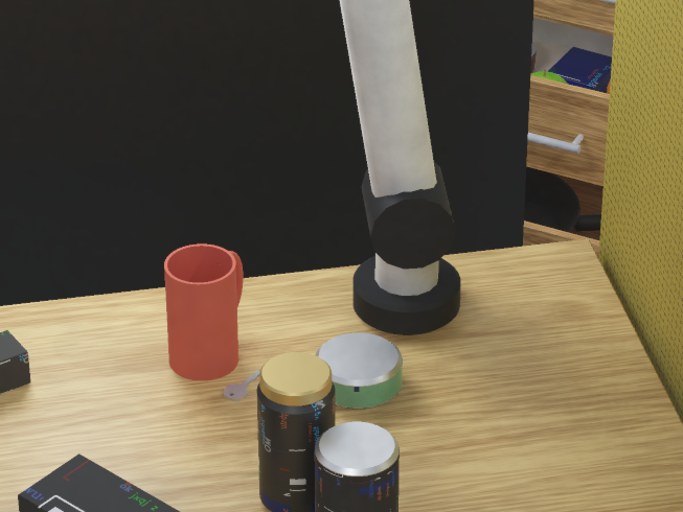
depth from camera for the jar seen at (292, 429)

~2.2 metres.

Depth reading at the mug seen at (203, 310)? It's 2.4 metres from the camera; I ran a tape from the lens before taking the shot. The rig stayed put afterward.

2.4 metres.

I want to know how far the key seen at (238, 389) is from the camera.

~2.43 metres.

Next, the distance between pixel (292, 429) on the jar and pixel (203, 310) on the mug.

~0.23 metres.

